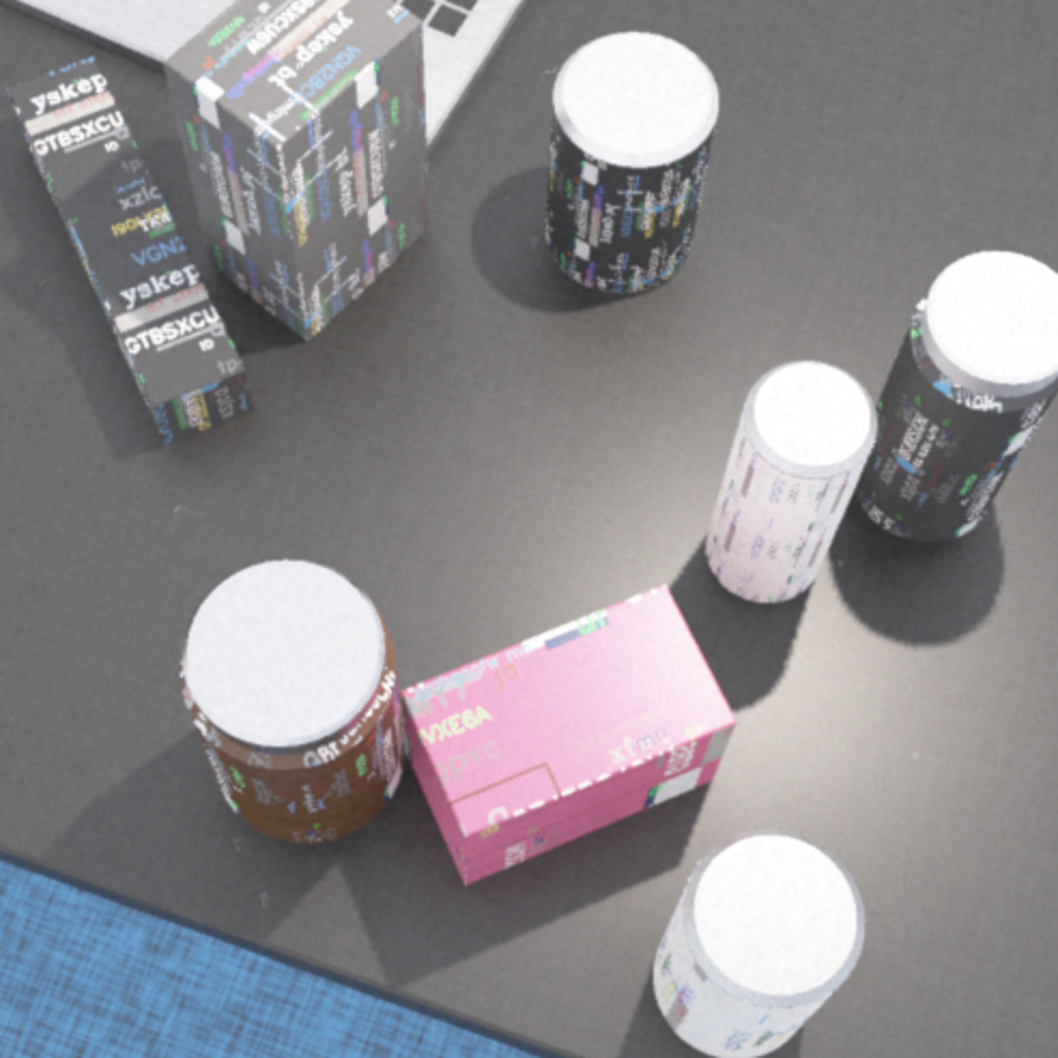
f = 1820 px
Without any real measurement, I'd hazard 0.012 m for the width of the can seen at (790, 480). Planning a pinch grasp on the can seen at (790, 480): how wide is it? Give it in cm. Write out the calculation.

Distance from the camera ≈ 74.3 cm
Opposite edges: (730, 463), (846, 501)
Apparent size = √((846 − 730)² + (501 − 463)²) = 122 px
Real size = distance from the camera × apparent size / focal length = 74.3 × 122 / 1820 = 5.0 cm
